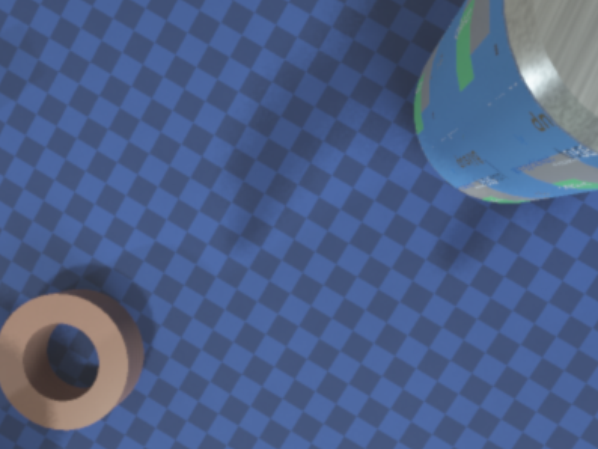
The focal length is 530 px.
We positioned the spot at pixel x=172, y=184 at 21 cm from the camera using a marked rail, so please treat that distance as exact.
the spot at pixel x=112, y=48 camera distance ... 21.2 cm
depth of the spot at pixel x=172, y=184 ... 21 cm
